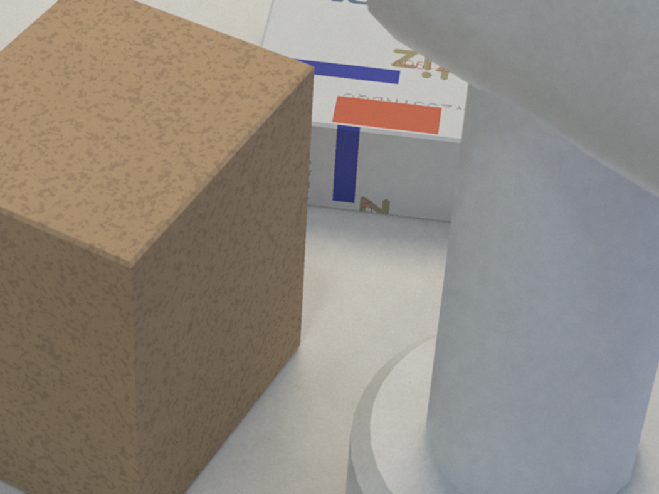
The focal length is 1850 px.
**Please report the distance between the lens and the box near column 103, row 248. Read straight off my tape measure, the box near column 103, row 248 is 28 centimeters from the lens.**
The camera is 28 centimeters from the box near column 103, row 248.

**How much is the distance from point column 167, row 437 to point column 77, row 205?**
Straight line: 5.1 centimeters.

